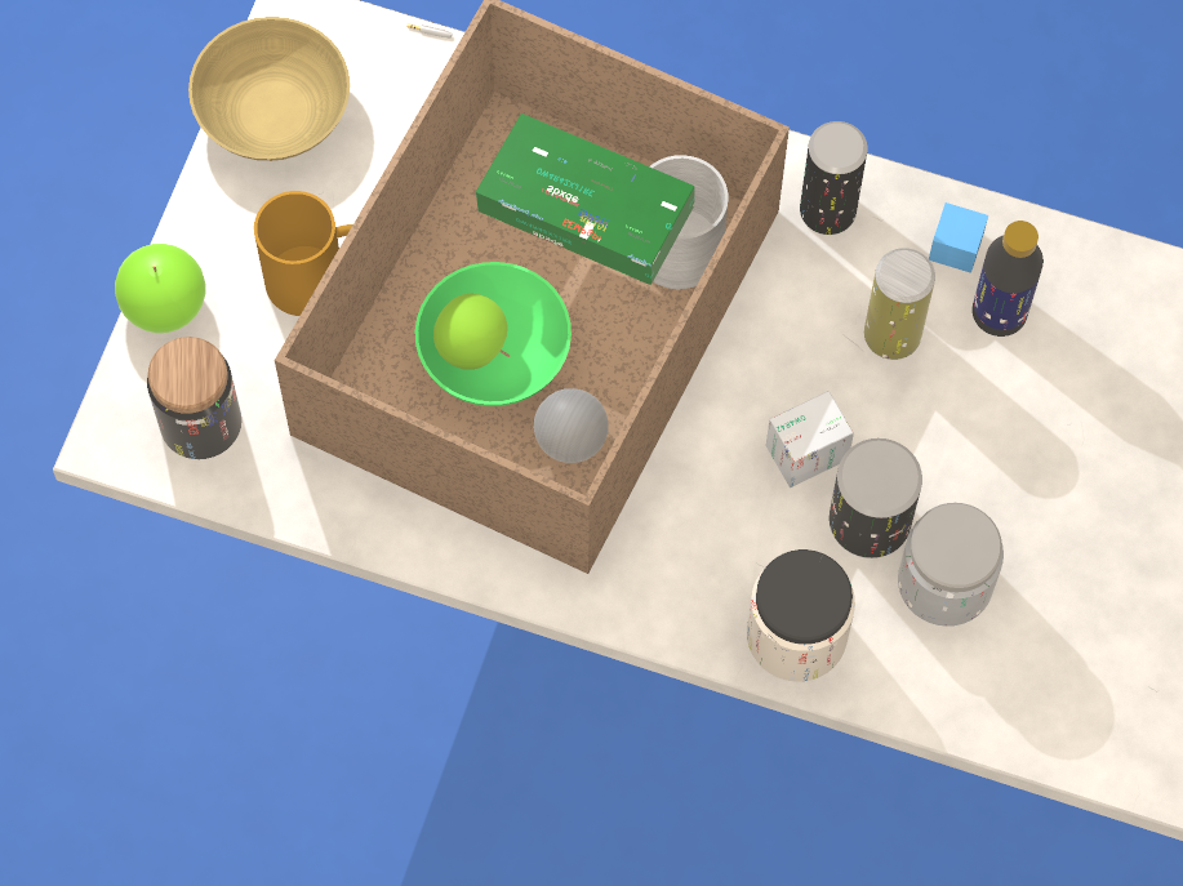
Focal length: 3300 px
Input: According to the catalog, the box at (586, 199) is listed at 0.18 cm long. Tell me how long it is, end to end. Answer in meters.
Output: Roughly 0.18 meters. The 0.18 cm figure must have the wrong number or unit.
